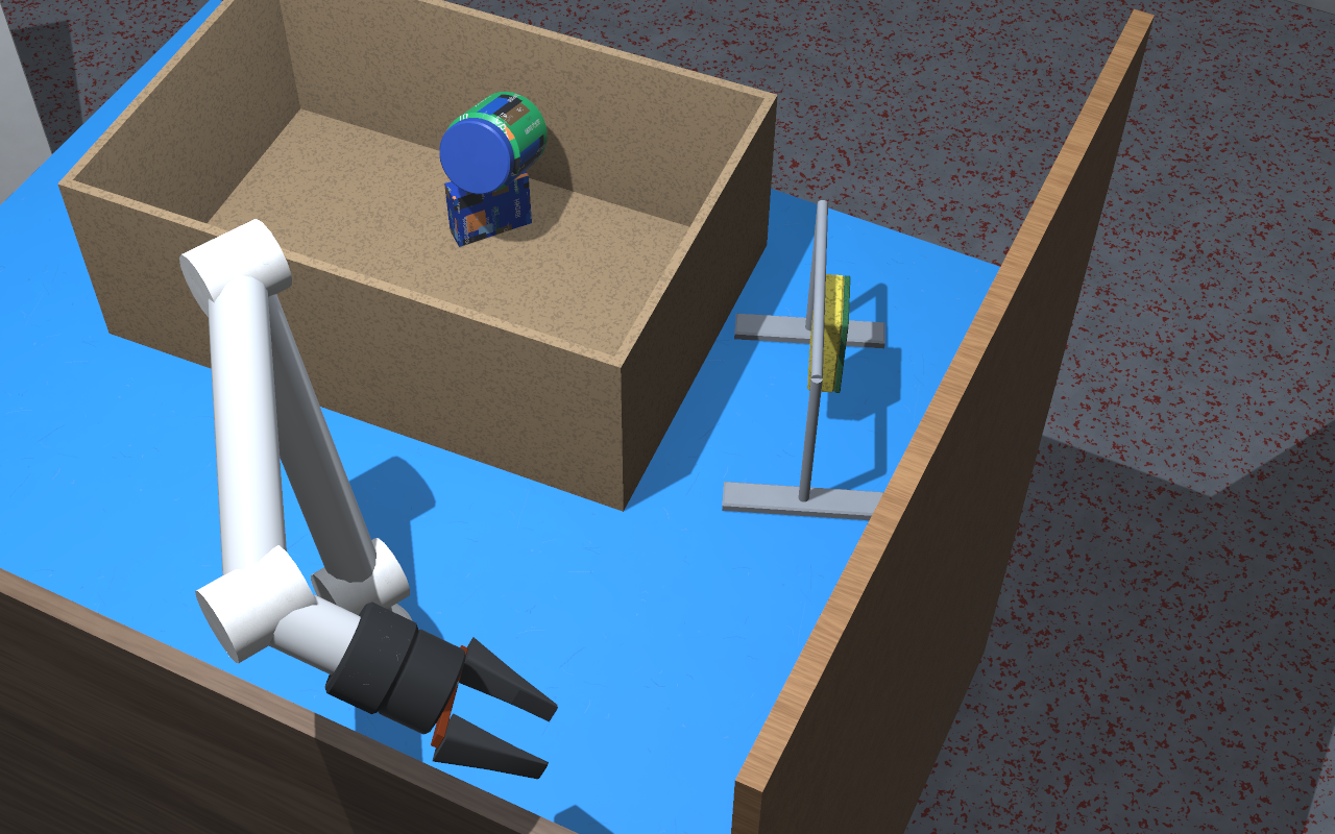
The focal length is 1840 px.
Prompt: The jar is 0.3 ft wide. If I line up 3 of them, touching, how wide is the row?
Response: That comes to 0.9 ft.

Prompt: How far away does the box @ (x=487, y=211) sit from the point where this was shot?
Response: 7.2 ft from the camera.

